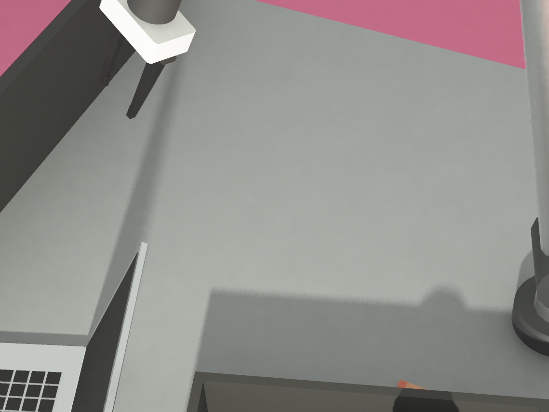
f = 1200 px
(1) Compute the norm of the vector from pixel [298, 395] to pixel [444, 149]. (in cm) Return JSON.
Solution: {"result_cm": 48.7}
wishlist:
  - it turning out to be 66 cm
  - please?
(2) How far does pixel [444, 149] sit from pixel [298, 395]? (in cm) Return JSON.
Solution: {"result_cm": 48.7}
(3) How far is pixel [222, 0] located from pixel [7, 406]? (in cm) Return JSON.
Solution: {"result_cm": 79}
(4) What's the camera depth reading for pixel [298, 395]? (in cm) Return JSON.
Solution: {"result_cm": 129.2}
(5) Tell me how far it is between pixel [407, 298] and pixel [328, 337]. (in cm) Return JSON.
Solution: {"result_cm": 11.2}
